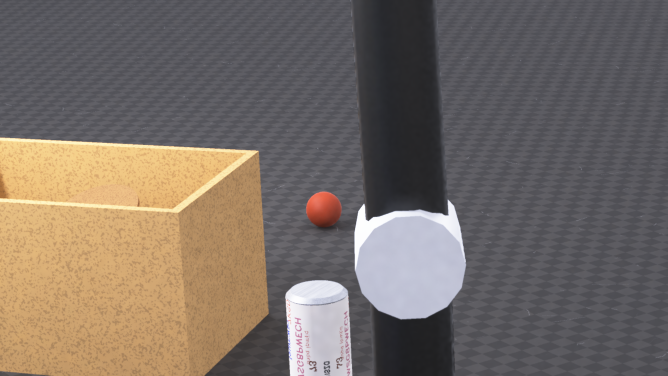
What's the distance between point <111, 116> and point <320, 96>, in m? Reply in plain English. Approximately 0.29 m.
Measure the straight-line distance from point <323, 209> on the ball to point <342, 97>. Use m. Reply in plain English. That's roughly 0.58 m.
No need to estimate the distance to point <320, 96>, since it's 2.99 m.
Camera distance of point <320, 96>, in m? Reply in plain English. Using the given value, 2.99 m.
